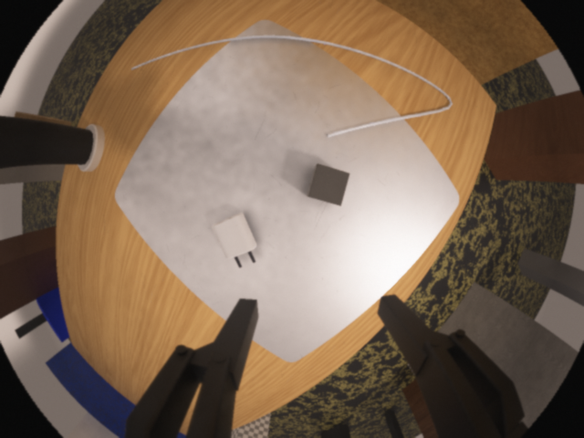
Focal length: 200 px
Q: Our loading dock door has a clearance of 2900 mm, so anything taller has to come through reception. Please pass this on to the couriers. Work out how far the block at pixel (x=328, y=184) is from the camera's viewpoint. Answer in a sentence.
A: The camera sees the block at pixel (x=328, y=184) at a depth of 187 mm.
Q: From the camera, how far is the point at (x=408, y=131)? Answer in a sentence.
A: In camera coordinates, the point at (x=408, y=131) has a depth of 207 mm.
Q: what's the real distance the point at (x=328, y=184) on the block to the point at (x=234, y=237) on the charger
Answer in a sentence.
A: A straight line from the point at (x=328, y=184) on the block to the point at (x=234, y=237) on the charger would be 115 mm long.
